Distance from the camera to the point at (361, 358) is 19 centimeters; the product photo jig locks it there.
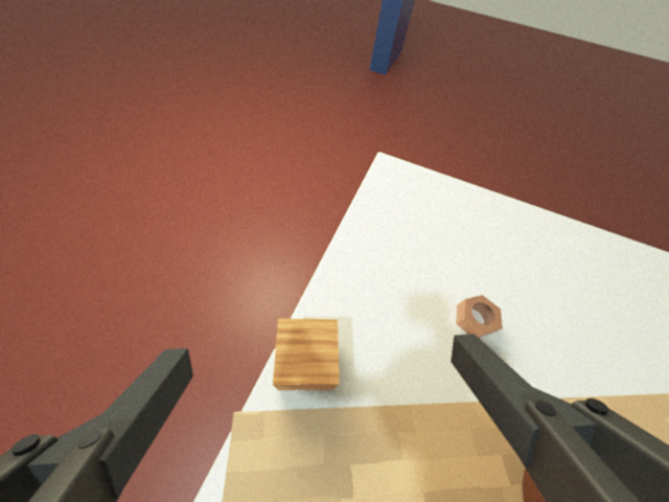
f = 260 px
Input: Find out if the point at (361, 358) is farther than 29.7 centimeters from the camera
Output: nope
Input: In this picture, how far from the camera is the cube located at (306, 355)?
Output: 15.3 centimeters
